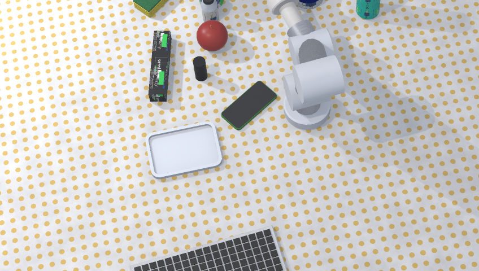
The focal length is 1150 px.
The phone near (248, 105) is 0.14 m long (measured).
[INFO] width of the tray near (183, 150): 0.17 m
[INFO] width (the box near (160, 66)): 0.05 m
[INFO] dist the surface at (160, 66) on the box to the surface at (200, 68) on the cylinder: 0.11 m
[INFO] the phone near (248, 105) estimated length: 0.14 m
